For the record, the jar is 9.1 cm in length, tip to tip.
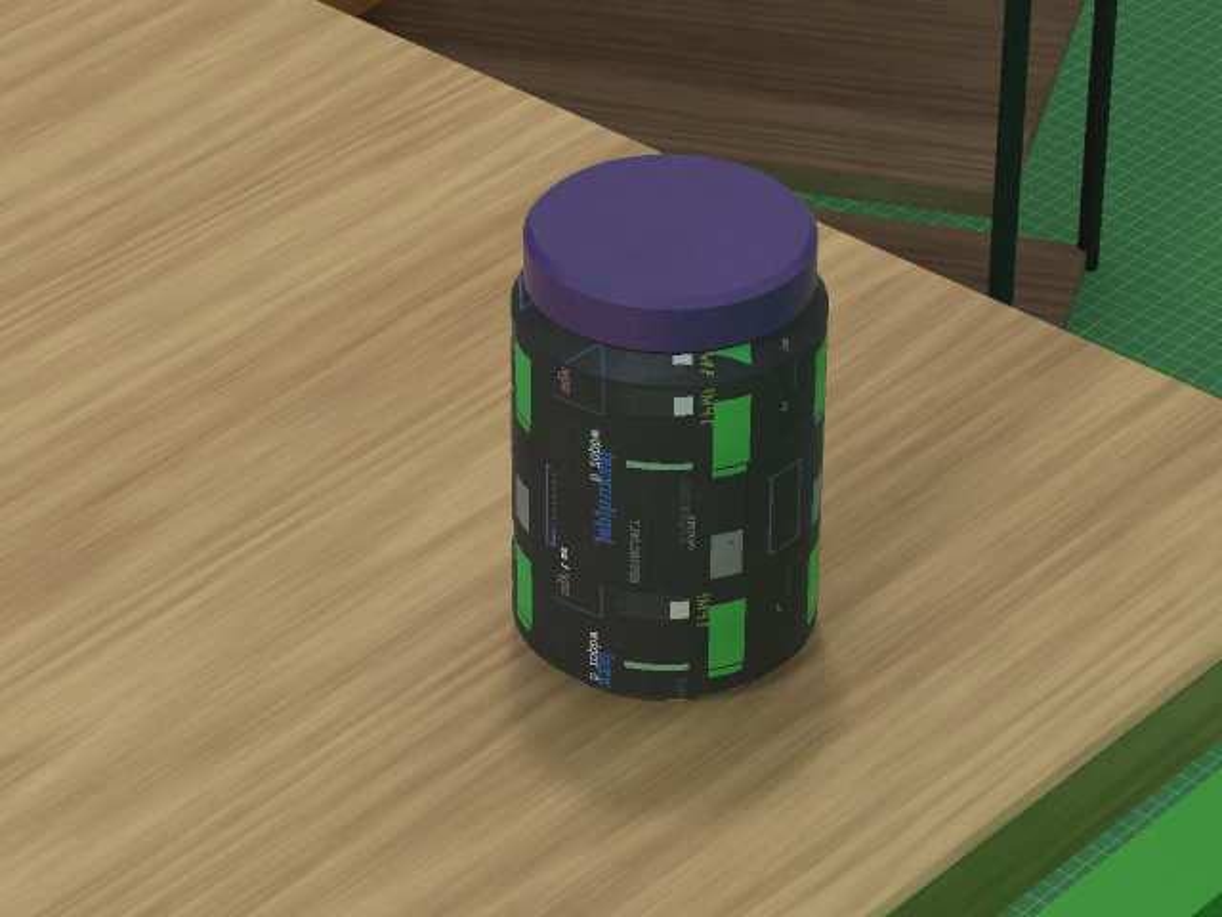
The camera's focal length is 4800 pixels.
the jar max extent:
9.1 cm
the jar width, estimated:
5.2 cm
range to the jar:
77.4 cm
